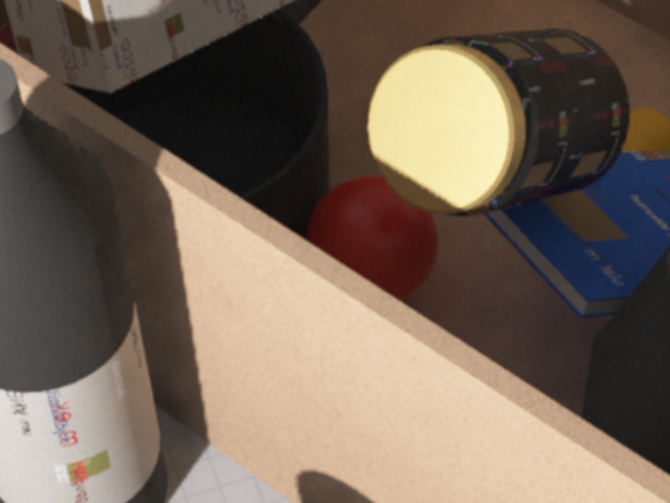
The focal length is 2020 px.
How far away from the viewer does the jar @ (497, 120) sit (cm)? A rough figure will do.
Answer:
92 cm
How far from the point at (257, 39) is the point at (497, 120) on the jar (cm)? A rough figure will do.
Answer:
27 cm
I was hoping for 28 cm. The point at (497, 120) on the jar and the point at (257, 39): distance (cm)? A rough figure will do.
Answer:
27 cm
